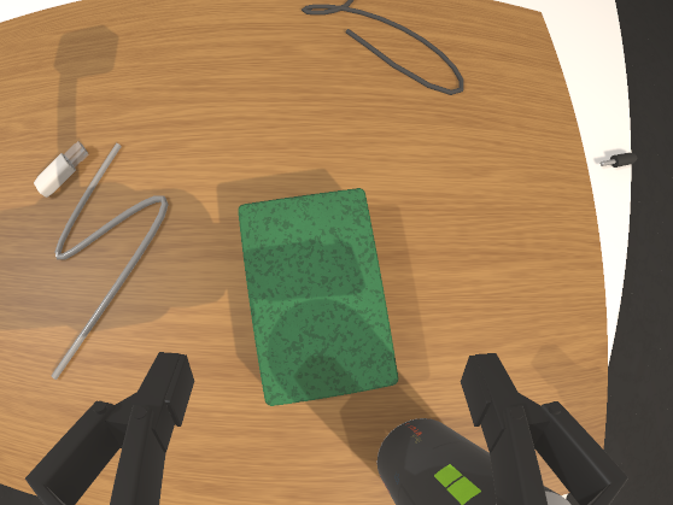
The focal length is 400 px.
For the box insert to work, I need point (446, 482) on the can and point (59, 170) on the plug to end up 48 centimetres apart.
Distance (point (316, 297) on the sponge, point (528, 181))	18 centimetres.
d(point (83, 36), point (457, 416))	42 centimetres.
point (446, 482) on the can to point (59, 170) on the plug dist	29 centimetres.
